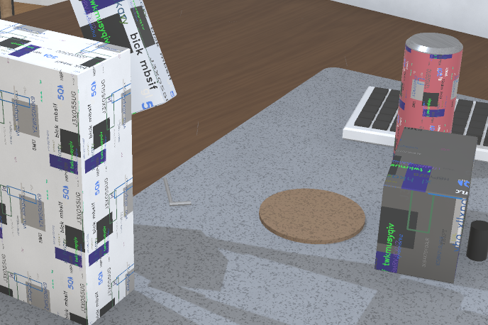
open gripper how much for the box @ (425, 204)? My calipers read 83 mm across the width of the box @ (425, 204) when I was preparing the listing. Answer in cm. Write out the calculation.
Physical size = 8.3 cm (given)
So the width is 8.3 cm.
